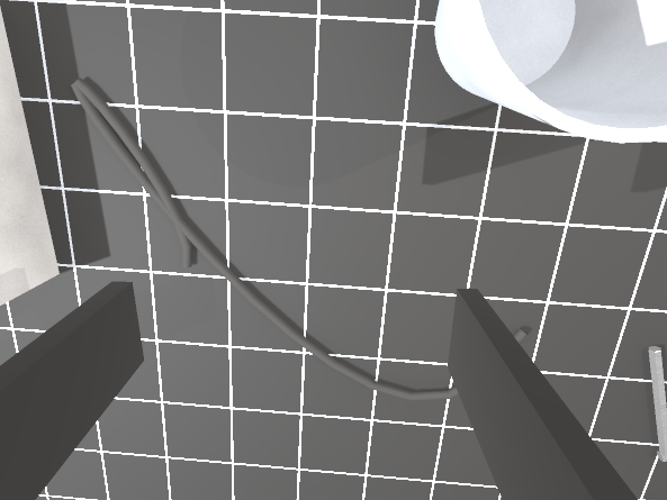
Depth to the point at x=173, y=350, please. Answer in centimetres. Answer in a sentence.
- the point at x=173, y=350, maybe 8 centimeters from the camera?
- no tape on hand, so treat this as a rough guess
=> Along the camera's viewing axis, the point at x=173, y=350 is 22.6 cm out.
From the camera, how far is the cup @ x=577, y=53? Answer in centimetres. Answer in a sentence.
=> Along the camera's viewing axis, the cup @ x=577, y=53 is 15.7 cm out.
